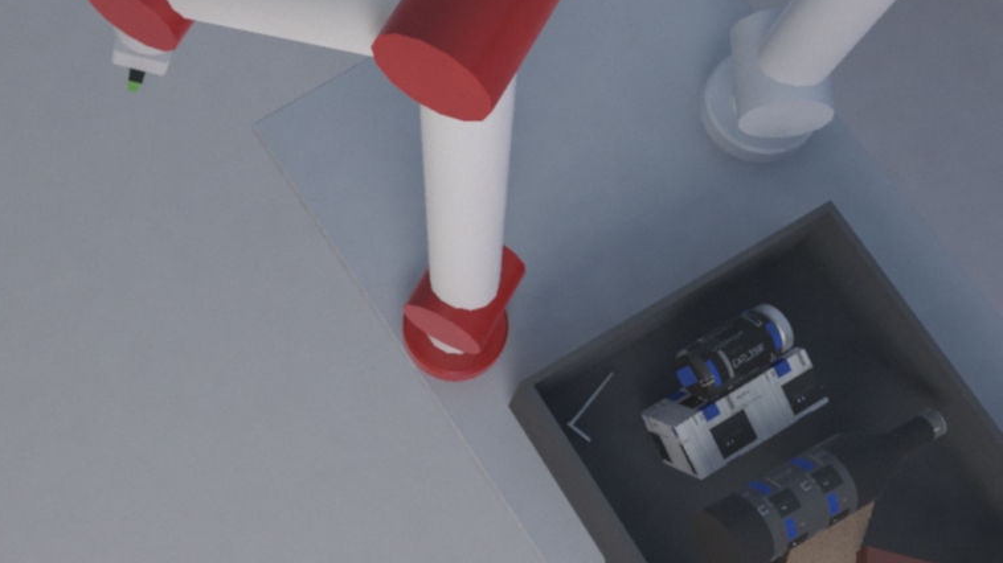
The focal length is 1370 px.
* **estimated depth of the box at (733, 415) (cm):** 143
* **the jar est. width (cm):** 6
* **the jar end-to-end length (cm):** 13
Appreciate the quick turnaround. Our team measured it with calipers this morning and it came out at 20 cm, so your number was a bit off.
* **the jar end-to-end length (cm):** 20
